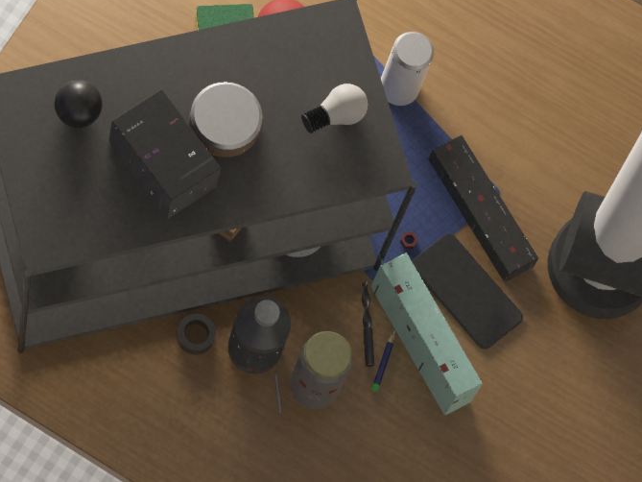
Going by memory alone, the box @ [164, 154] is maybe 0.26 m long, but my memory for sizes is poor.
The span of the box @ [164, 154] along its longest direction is 0.13 m.
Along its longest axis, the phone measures 0.15 m.
